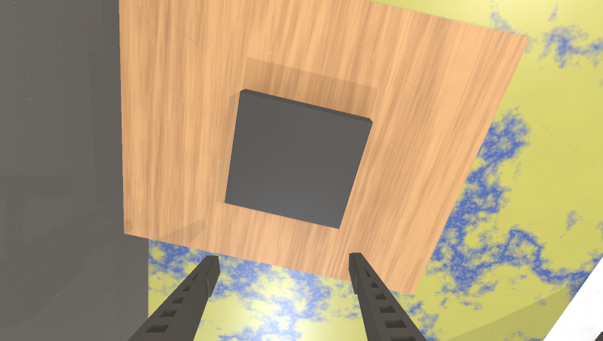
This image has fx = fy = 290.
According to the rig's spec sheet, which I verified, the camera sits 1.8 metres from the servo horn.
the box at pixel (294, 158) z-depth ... 0.306 metres
